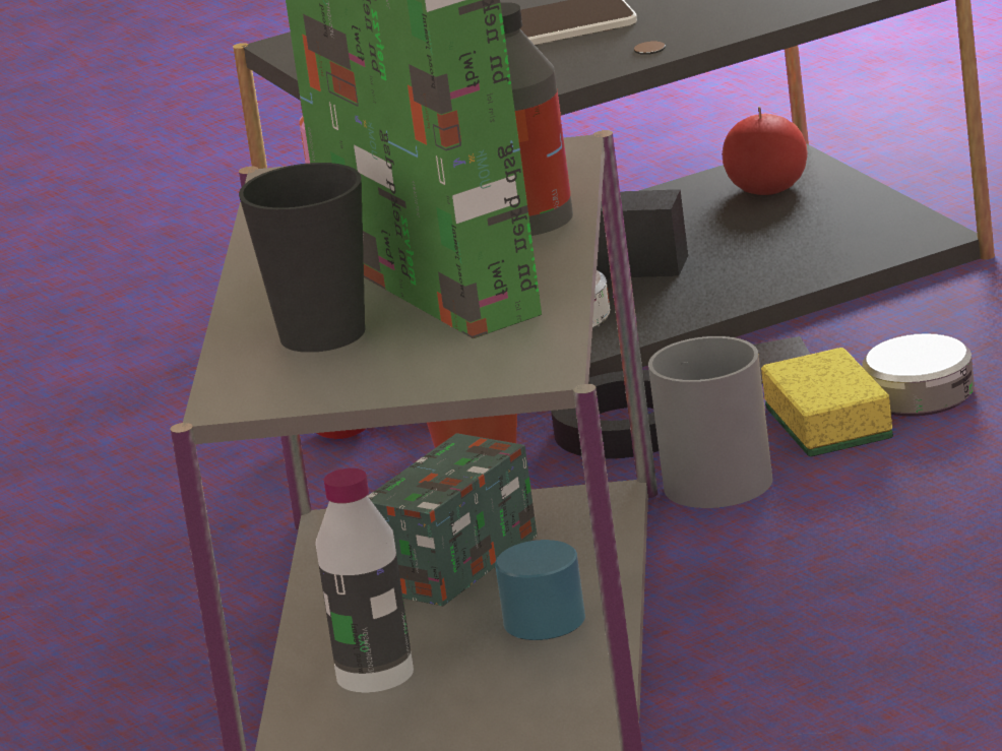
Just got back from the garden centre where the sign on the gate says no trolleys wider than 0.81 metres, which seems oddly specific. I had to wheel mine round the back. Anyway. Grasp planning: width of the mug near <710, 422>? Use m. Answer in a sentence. I'd put it at 0.08 metres.
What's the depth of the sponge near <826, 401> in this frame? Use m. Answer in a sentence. I'd say 3.61 metres.
